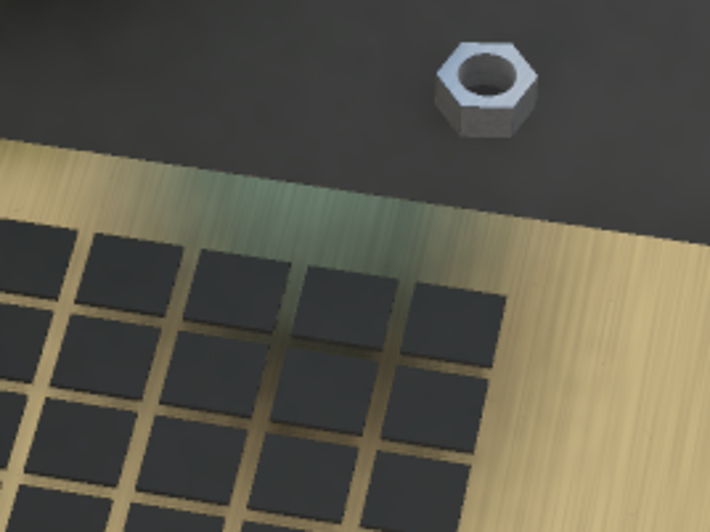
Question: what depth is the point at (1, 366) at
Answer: Roughly 0.713 m from the viewpoint.

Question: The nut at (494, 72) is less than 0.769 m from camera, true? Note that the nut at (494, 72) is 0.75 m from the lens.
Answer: yes

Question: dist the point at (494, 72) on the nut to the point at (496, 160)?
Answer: It comes to 0.018 m.

